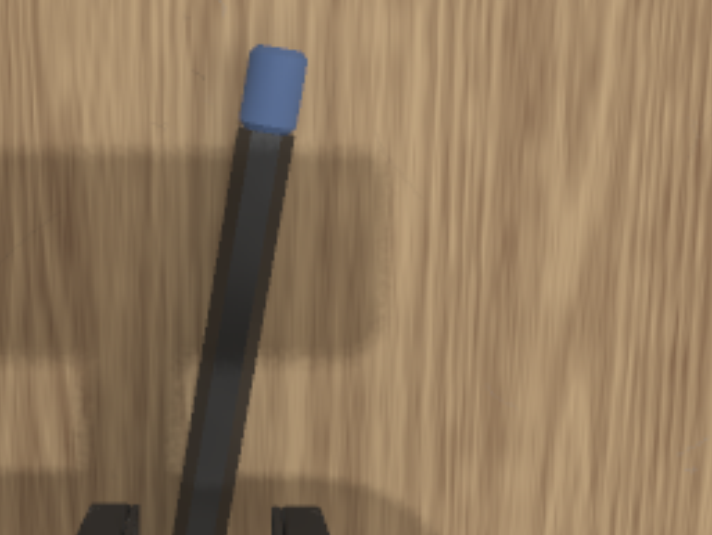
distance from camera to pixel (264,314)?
0.131 m
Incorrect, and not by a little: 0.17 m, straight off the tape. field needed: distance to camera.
0.17 m
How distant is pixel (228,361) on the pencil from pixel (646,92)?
0.095 m
